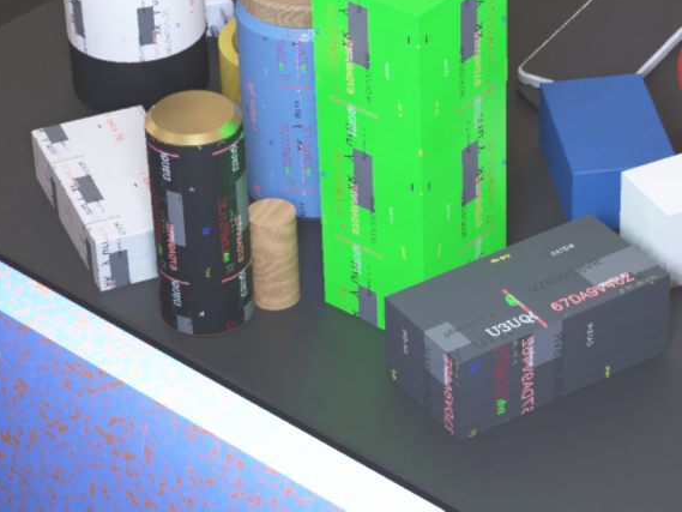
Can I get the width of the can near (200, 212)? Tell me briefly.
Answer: The width of the can near (200, 212) is 5 cm.
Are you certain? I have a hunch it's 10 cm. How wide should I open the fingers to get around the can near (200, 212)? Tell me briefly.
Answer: The can near (200, 212) has a width of 5 cm.
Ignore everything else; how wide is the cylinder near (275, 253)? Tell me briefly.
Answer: Edge to edge, the cylinder near (275, 253) spans 3 cm.
